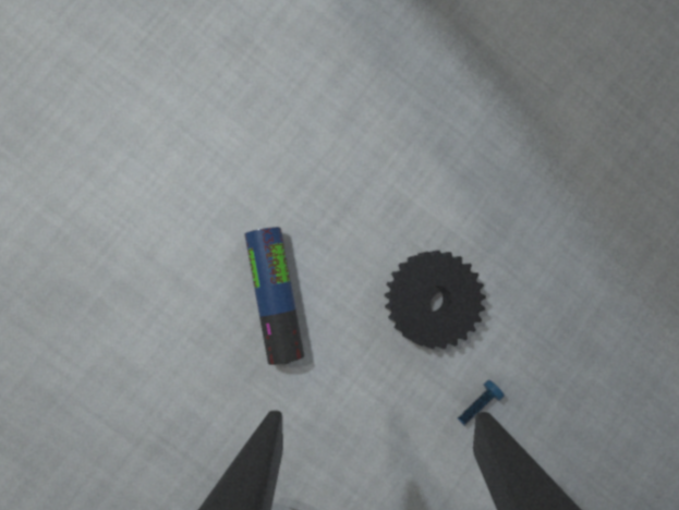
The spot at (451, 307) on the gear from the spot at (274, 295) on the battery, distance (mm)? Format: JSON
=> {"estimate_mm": 88}
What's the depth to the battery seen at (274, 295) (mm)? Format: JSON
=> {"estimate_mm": 229}
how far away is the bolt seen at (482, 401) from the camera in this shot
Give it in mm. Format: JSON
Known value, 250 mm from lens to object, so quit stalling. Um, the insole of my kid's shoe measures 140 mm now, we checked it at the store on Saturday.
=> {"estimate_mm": 250}
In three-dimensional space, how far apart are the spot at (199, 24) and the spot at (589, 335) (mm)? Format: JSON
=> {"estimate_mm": 267}
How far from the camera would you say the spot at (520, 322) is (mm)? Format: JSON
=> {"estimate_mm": 262}
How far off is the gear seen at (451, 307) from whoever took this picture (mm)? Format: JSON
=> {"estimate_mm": 244}
